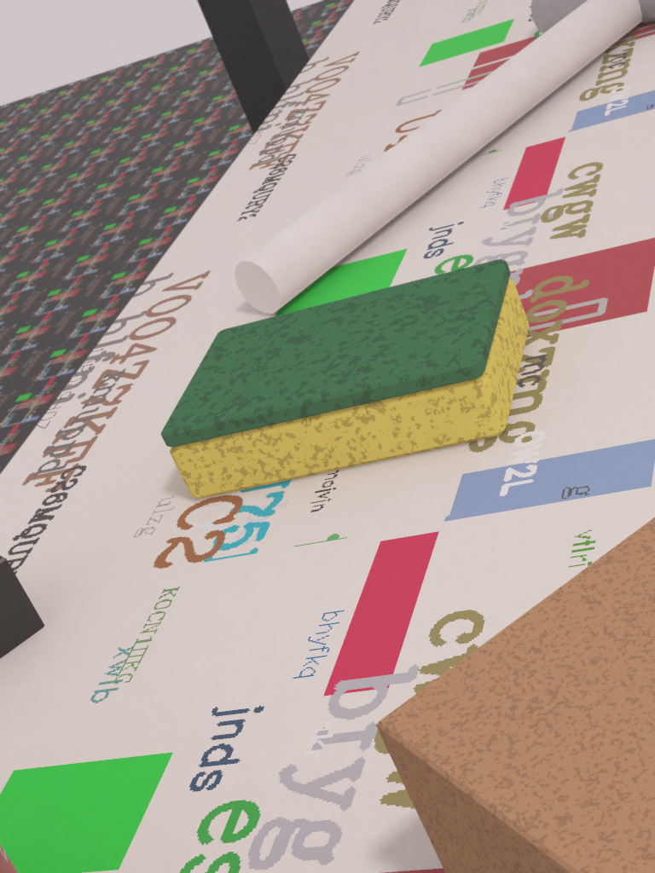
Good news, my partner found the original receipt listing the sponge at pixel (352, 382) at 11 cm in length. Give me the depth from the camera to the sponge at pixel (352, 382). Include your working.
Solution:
True size: about 11.0 cm (your figure)
Edges: (161, 433), (525, 340)
Size in the image = sqrt((525 - 161)^2 + (433 - 340)^2) = 376 px
Focal length: about 1530 px
Distance = focal length * true size / size in the image = 1530 * 11.0 / 376 = 44.8 cm
